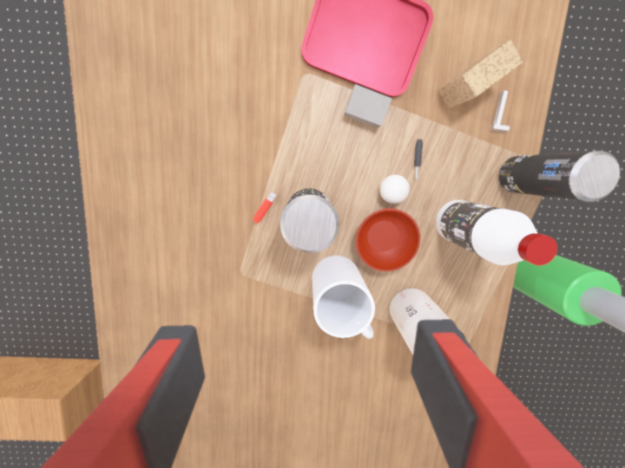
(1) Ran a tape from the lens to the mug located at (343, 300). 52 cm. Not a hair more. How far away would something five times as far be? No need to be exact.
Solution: 260 cm
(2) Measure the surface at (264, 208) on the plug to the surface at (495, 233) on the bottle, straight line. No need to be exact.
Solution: roughly 31 cm
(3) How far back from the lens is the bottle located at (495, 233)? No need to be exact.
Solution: roughly 36 cm
